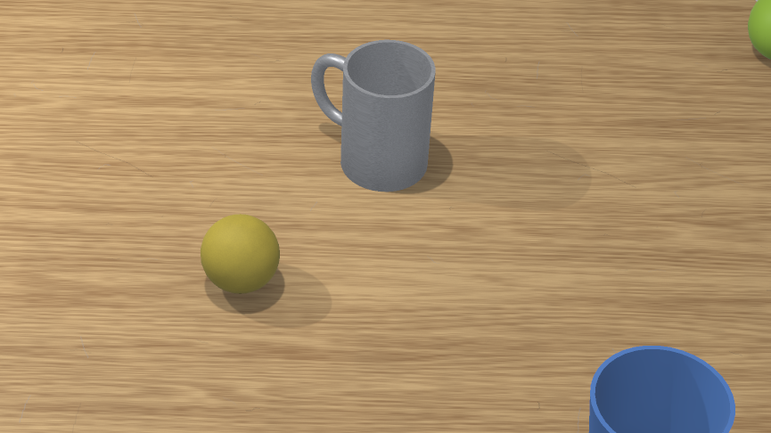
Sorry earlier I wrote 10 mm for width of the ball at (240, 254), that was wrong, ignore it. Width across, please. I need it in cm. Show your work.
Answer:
Distance ≈ 106.8 cm
Edges: (212, 226), (267, 281)
Span in pixels = √((267 − 212)² + (281 − 226)²) = 78 px
Focal length ≈ 1520 px
Physical span = distance × span in pixels / focal length = 106.8 × 78 / 1520 = 5.5 cm
